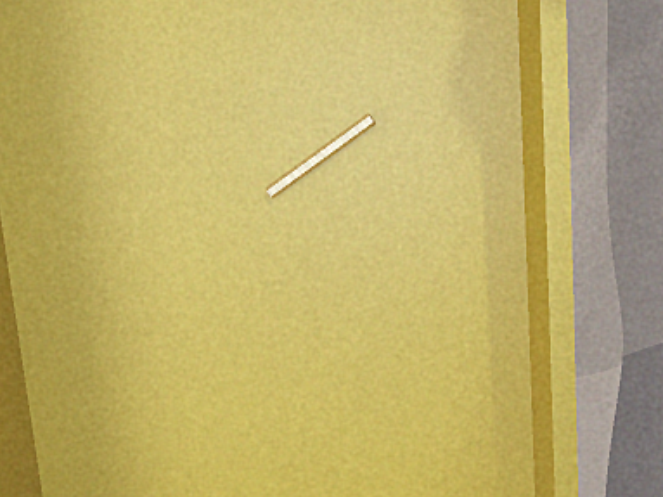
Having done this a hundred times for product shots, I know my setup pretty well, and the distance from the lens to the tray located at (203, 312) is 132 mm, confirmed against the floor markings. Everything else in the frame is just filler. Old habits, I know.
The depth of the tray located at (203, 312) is 132 mm.
